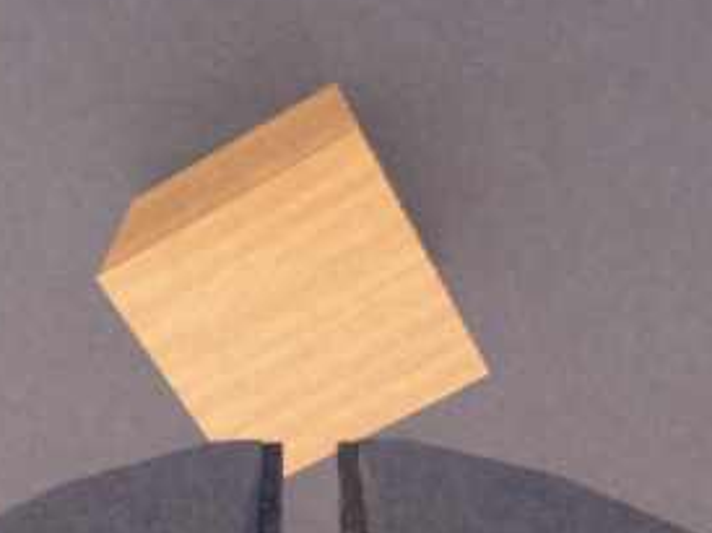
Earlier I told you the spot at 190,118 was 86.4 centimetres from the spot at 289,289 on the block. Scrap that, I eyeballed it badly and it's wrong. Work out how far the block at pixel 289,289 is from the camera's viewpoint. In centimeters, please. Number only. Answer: 15.2
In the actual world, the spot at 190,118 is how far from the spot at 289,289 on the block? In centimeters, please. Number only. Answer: 5.4
